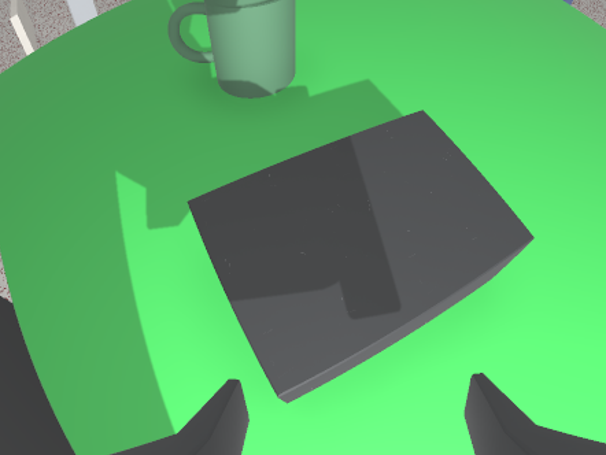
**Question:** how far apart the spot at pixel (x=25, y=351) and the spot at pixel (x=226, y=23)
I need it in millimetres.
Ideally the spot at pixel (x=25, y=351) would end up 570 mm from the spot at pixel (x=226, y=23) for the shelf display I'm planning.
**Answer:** 706 mm

